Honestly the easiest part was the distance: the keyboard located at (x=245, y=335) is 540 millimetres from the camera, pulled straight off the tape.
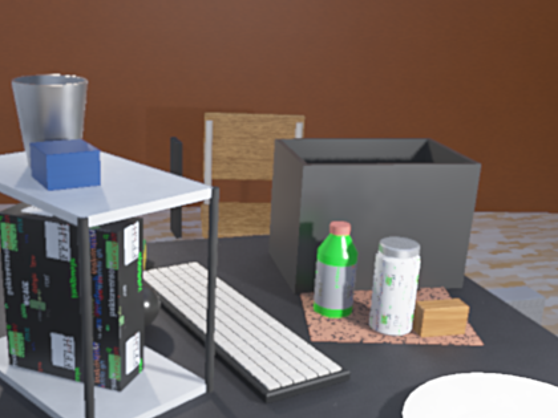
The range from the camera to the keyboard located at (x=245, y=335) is 540 millimetres.
